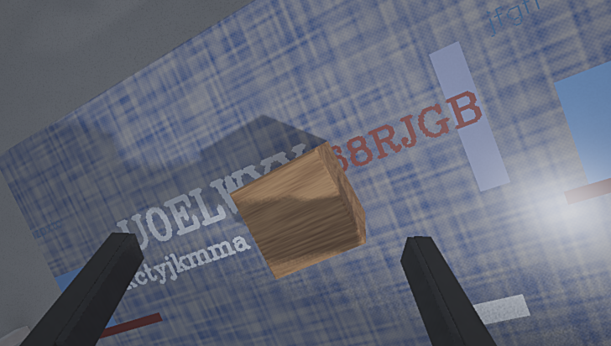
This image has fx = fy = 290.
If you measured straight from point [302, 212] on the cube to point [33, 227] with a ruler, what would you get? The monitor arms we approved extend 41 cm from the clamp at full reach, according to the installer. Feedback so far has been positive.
23.3 cm.

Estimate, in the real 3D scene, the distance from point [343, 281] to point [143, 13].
118.9 cm.

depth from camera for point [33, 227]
22.1 cm.

